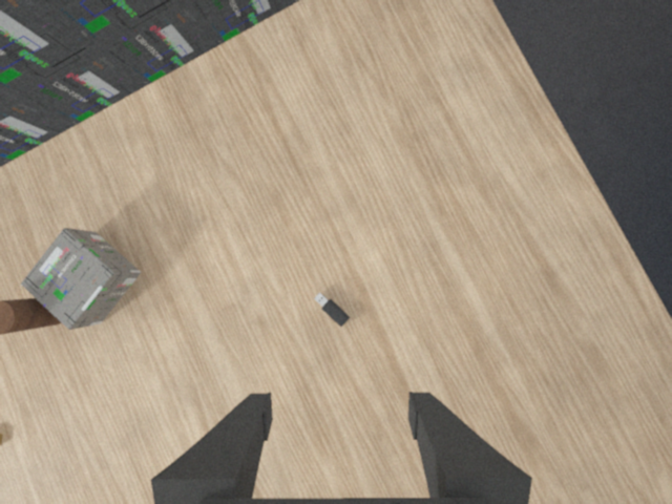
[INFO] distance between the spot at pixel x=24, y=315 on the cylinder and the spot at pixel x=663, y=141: 162.4cm
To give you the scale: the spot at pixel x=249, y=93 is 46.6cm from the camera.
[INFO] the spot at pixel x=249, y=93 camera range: 46.6cm
